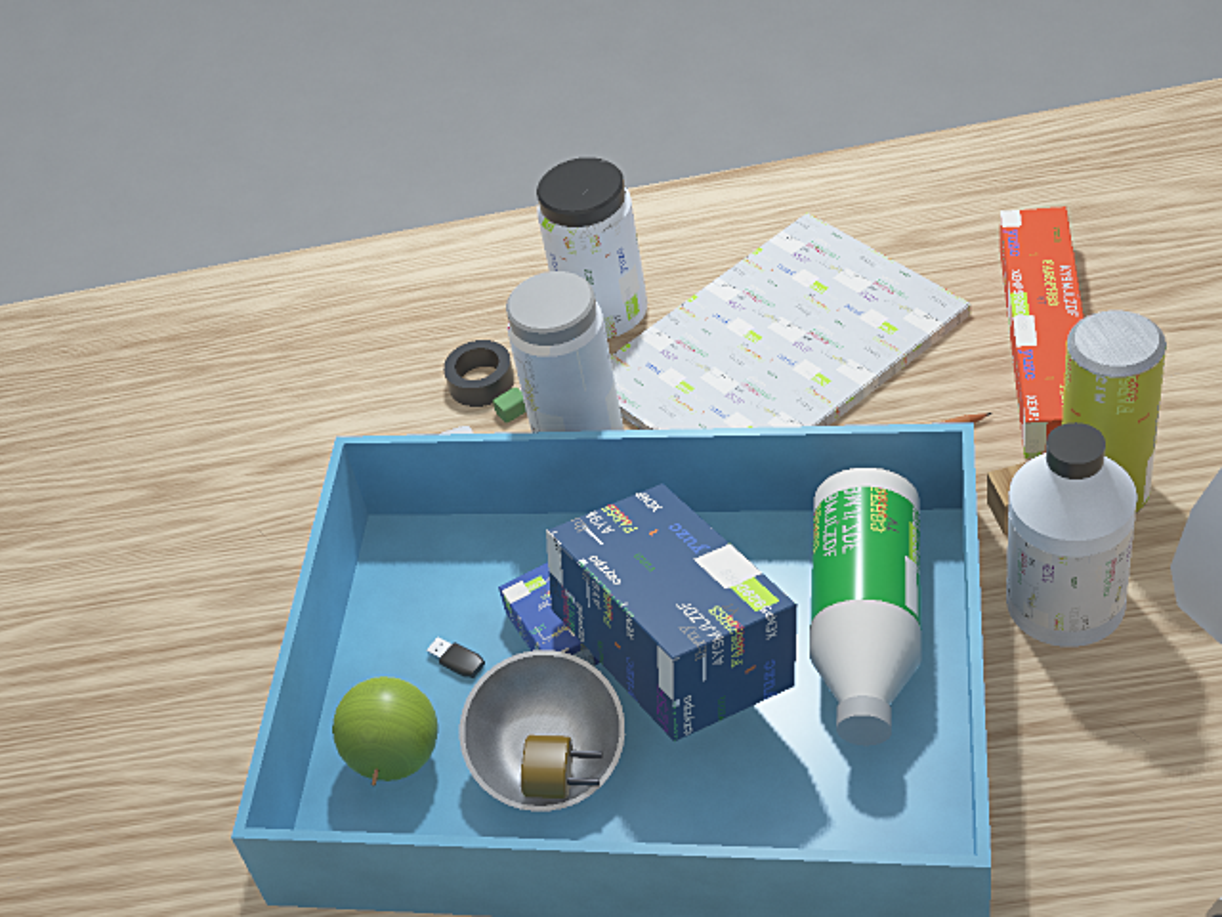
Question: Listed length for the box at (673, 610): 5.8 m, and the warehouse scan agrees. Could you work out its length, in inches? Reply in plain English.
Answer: I think there's been a mix-up: it looks like 5.8 inches, not 5.8 m.

